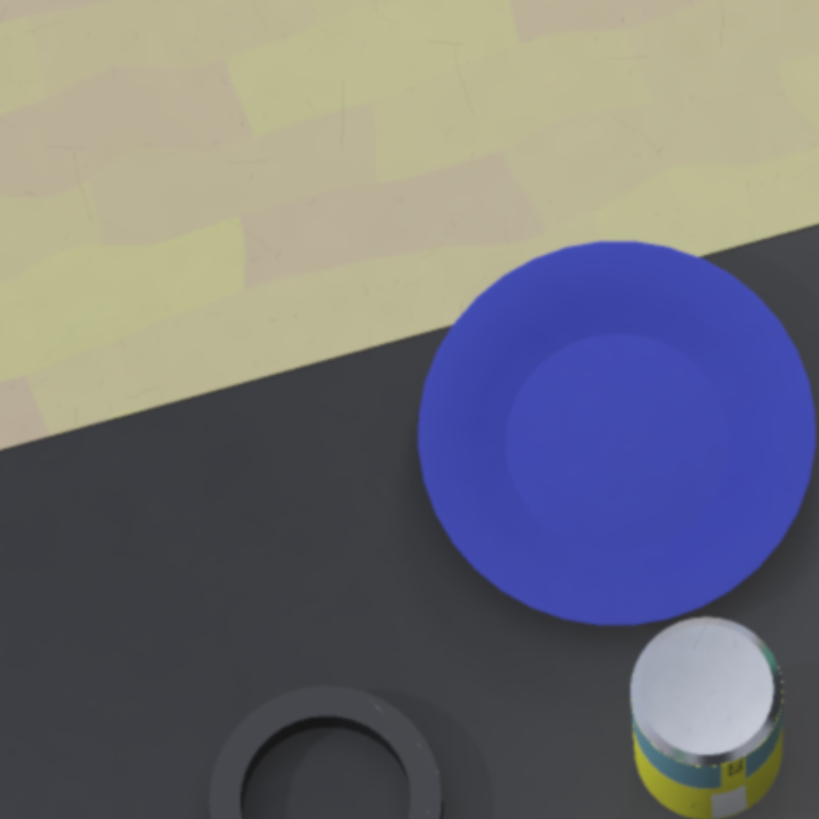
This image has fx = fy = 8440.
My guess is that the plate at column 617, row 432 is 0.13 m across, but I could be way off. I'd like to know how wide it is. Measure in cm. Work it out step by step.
Depth: about 379.9 cm
Edge pixels: (420, 432), (814, 432)
Span in pixels = 814 - 420 = 394 px
Real span = depth * span in pixels / focal length = 379.9 * 394 / 8440 = 17.7 cm
